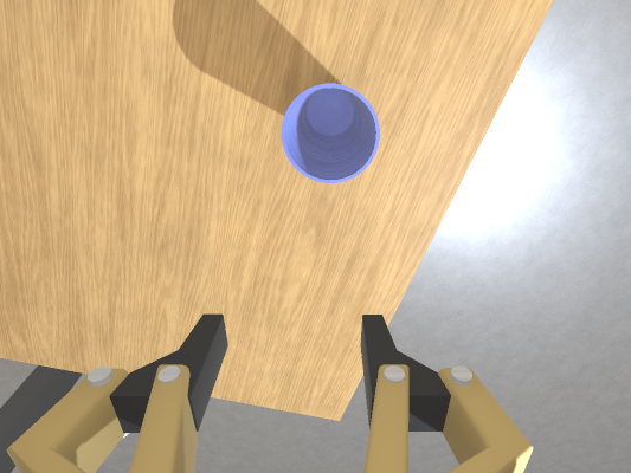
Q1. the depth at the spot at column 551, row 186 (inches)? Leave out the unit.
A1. 51.5

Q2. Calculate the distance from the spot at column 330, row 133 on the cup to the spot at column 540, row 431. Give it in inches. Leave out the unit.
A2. 92.6

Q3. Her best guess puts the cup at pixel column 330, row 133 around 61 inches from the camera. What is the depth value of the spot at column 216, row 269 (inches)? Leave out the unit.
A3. 19.1

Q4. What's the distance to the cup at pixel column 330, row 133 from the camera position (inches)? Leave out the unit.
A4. 15.5

